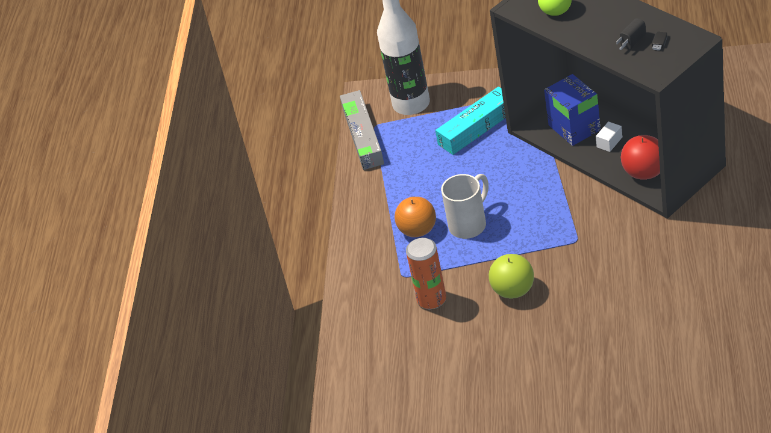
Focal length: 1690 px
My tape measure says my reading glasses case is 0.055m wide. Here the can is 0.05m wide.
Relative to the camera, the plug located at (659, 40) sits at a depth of 2.8m.
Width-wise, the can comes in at 0.05m.
